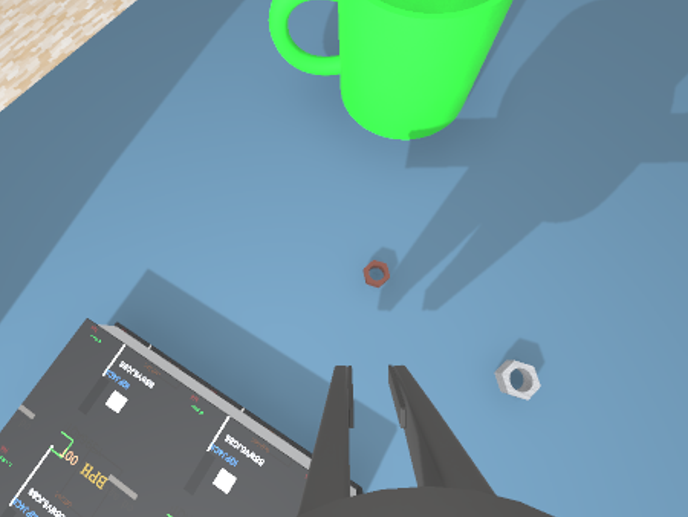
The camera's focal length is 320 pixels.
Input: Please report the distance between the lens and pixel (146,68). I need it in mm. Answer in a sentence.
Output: The camera is 223 millimetres from pixel (146,68).
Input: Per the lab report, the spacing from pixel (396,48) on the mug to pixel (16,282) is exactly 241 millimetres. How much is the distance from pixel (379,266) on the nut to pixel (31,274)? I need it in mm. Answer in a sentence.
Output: It comes to 201 millimetres.
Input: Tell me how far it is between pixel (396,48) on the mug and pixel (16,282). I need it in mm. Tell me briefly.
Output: 241 millimetres
